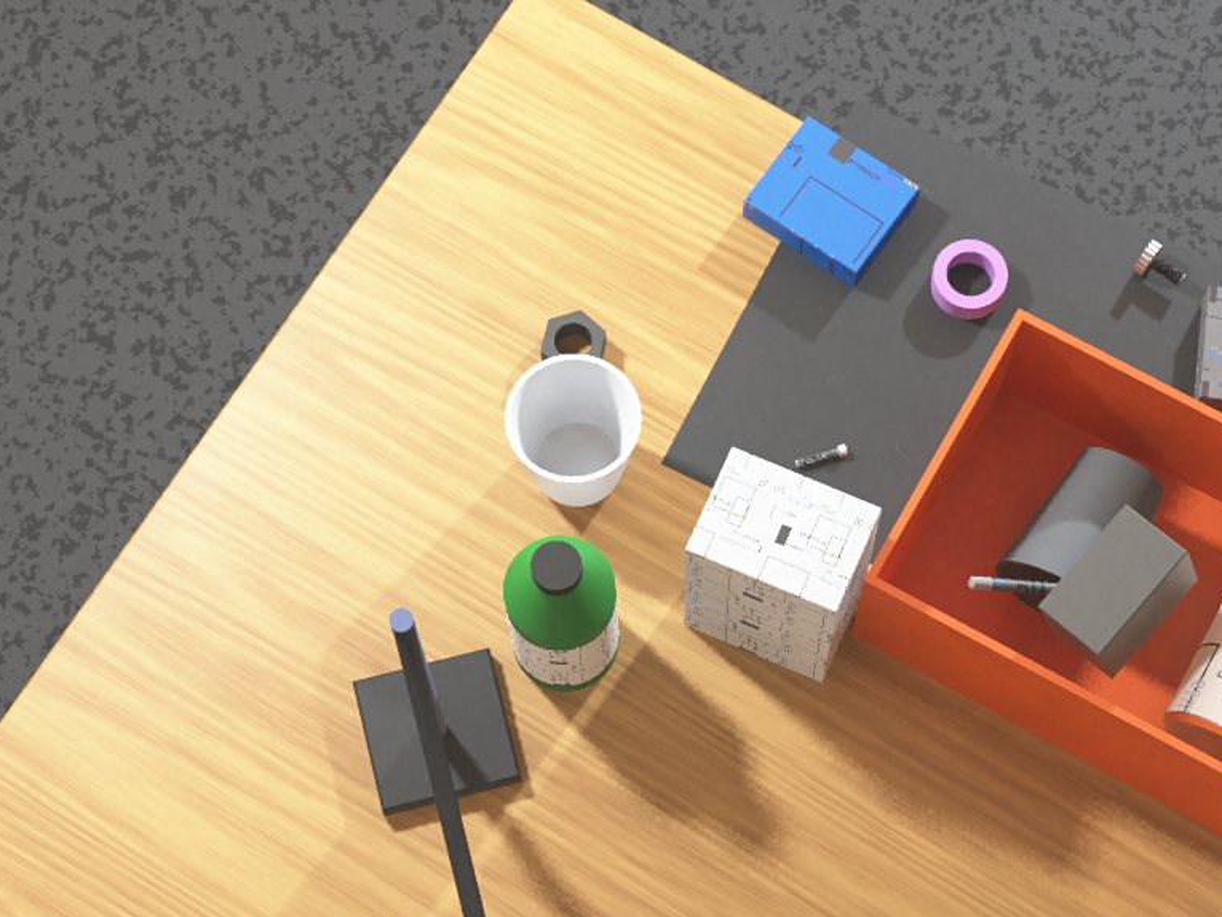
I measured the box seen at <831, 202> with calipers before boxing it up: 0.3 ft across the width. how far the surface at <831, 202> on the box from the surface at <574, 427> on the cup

Approximately 0.7 ft

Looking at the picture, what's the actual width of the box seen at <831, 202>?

0.3 ft

